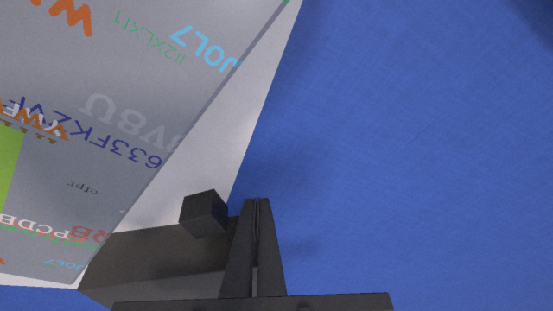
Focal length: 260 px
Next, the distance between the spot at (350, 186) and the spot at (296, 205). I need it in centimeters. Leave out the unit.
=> 3.1
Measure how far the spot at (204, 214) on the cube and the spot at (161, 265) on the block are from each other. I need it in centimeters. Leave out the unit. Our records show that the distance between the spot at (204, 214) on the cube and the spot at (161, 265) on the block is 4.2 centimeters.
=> 4.2
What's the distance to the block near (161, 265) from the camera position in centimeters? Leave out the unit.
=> 13.9
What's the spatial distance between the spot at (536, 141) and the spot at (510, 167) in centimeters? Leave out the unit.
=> 1.9
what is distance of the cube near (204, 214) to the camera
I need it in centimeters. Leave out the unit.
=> 12.7
